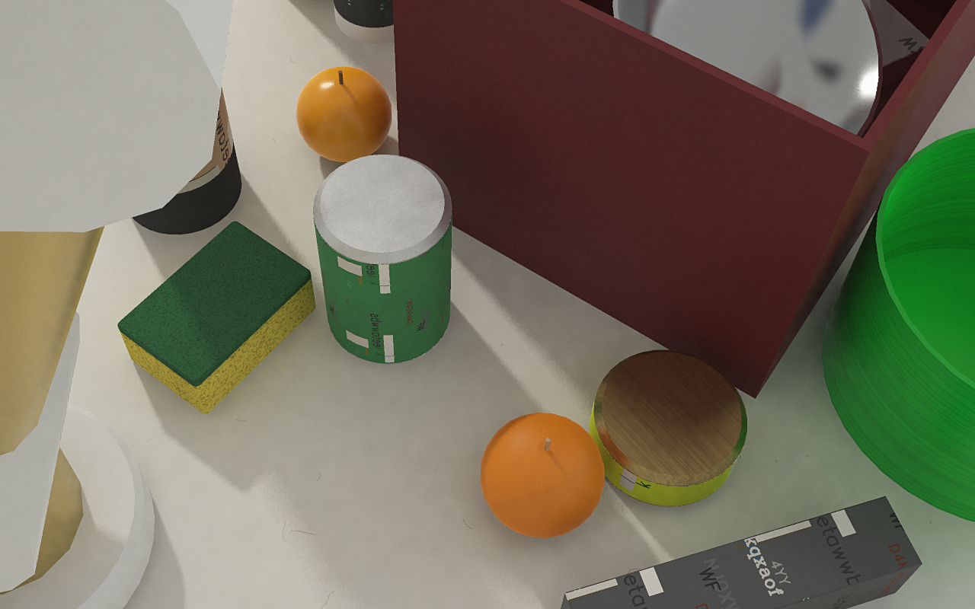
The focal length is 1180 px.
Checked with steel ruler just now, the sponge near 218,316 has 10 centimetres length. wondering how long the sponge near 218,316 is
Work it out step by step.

Real span ≈ 10.0 cm (your figure)
There's nothing to calculate: the length is 10.0 cm.
